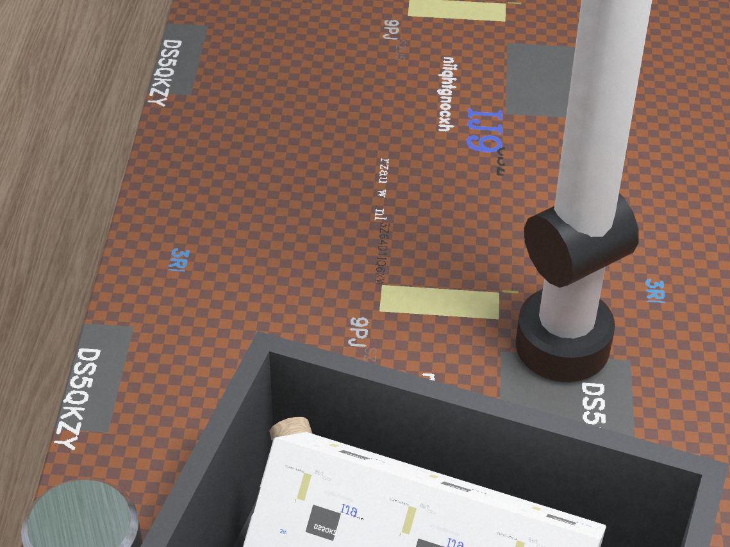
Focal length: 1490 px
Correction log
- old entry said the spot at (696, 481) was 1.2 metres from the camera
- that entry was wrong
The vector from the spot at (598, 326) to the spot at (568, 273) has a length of 0.09 metres.
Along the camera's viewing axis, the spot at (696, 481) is 0.88 metres out.
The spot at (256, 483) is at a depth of 0.99 metres.
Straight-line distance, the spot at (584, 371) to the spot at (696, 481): 0.2 metres.
